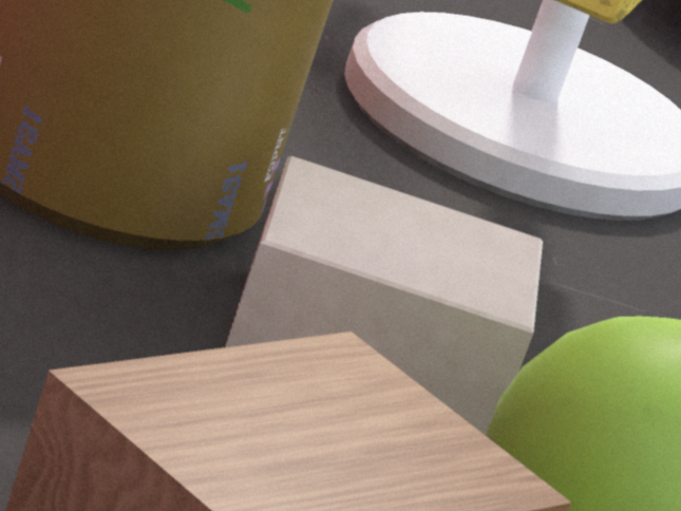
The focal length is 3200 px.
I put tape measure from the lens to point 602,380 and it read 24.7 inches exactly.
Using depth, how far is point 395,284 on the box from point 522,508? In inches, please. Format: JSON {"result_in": 5.3}
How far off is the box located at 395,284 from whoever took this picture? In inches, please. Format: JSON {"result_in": 27.8}
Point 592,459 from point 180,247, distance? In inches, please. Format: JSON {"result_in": 6.8}
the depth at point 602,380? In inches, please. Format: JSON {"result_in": 24.7}
